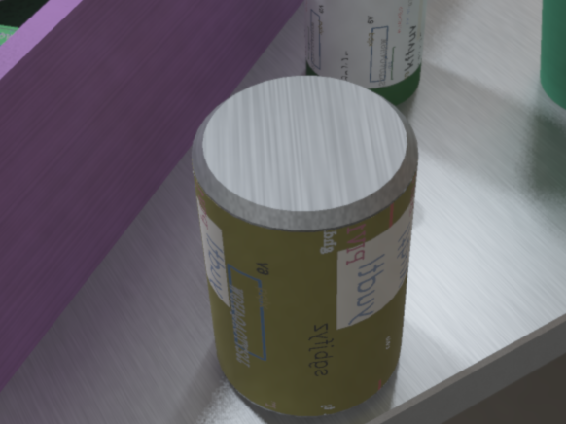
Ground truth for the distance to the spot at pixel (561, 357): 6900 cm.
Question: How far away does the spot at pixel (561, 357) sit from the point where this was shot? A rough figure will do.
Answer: About 126 cm, going by the photo. Is 6900 cm a typo?

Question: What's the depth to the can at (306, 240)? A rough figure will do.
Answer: It's roughly 31 cm from the lens.

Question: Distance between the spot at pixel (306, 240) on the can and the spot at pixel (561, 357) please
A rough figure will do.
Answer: It's about 103 cm.

